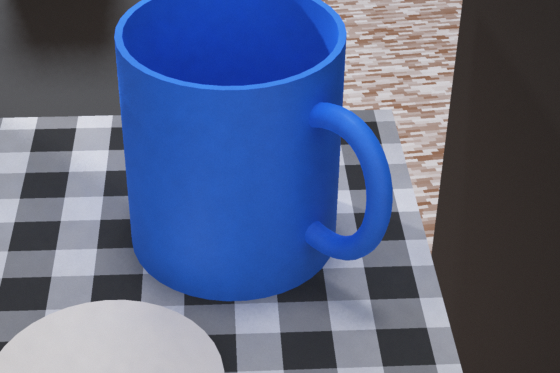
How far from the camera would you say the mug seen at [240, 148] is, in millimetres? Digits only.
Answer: 406
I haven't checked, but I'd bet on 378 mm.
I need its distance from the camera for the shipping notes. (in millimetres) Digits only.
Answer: 406
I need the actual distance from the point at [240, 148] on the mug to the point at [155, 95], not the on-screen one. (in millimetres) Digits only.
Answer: 37
